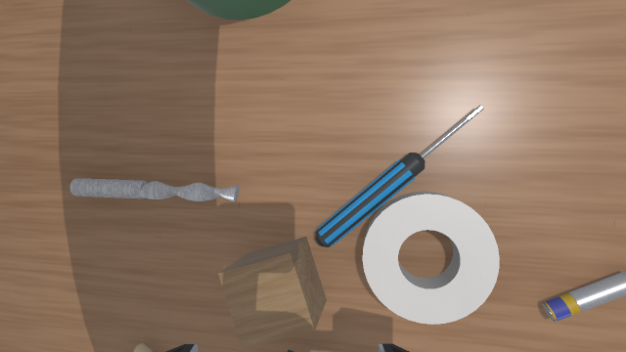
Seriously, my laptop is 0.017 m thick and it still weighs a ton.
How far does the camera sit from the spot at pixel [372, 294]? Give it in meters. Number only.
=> 0.218
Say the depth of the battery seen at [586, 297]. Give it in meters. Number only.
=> 0.188
